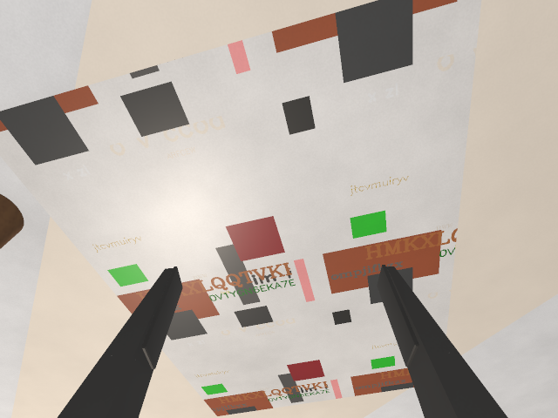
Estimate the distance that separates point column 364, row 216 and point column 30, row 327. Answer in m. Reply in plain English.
Going straight from point column 364, row 216 to point column 30, row 327 covers 0.235 m.
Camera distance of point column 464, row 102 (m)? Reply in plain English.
The camera is separated from point column 464, row 102 by 0.13 m.
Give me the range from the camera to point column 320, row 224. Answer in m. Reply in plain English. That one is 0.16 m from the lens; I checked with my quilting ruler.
Relative to the camera, point column 320, row 224 sits at a depth of 0.16 m.
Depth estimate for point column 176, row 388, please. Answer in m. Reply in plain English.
Along the camera's viewing axis, point column 176, row 388 is 0.252 m out.
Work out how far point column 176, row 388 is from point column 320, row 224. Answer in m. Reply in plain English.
Going straight from point column 176, row 388 to point column 320, row 224 covers 0.202 m.
